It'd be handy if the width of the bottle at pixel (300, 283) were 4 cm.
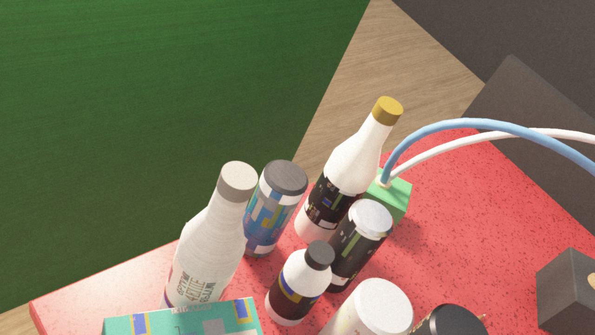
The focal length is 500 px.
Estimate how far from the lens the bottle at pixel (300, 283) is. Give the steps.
Real span ≈ 5.0 cm
Edges: (282, 268), (320, 296)
Span in the image = √((320 - 282)² + (296 - 268)²) = 47 px
Distance = focal length · real span / span in the image = 500 · 5.0 / 47 = 53.2 cm
